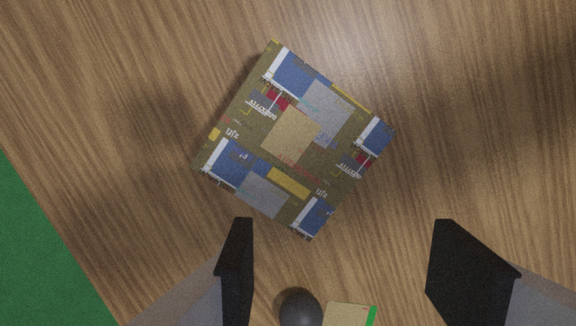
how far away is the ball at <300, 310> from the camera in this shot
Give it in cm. The ball at <300, 310> is at a depth of 27 centimeters.
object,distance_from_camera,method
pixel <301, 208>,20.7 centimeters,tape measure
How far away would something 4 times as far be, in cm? It works out to 82.8 centimeters.
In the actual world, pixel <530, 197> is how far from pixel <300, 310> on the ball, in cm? From pixel <300, 310> on the ball to pixel <530, 197> it is 24.5 centimeters.
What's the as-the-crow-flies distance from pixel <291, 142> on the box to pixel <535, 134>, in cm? A straight line from pixel <291, 142> on the box to pixel <535, 134> would be 23.6 centimeters long.
